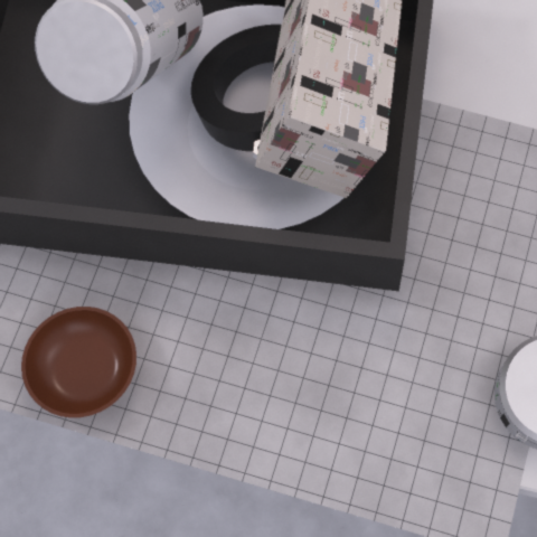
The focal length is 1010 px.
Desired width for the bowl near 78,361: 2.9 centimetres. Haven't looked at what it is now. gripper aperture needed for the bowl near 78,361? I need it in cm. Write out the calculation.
Depth: about 76.6 cm
Opposite edges: (21, 362), (135, 362)
Size in the image = 135 - 21 = 114 px
Real size = depth * size in the image / focal length = 76.6 * 114 / 1010 = 8.6 cm
